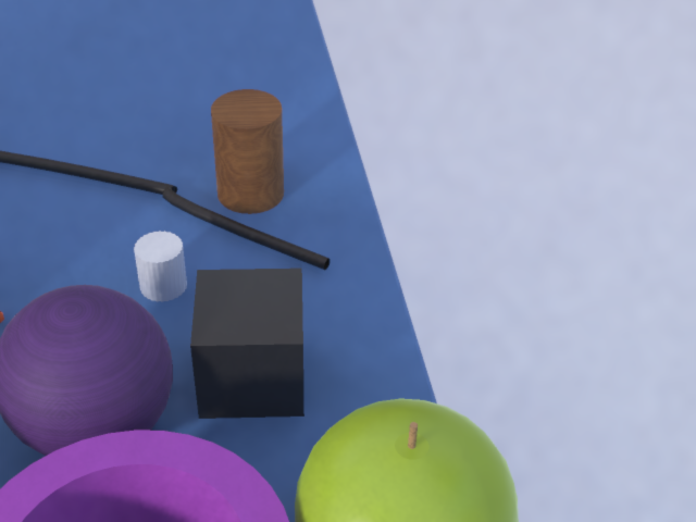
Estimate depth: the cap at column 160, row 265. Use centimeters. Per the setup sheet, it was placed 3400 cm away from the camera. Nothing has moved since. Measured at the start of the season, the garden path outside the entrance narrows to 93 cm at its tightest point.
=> About 46.8 cm, going by the photo. Is 3400 cm a typo?
